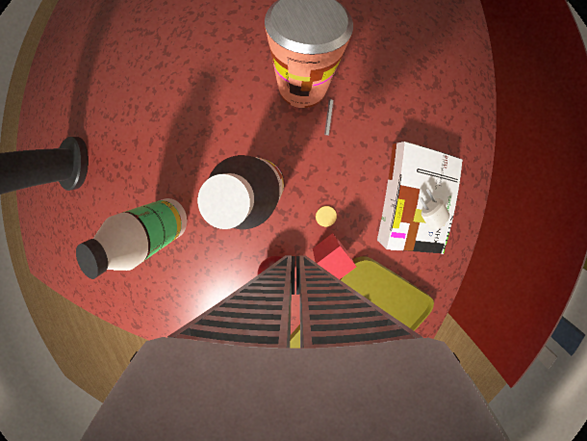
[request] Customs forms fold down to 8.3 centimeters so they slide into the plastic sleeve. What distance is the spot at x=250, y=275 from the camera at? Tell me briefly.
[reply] Roughly 27.4 centimeters from the viewpoint.
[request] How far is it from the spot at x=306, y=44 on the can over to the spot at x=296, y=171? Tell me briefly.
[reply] About 15.4 centimeters.
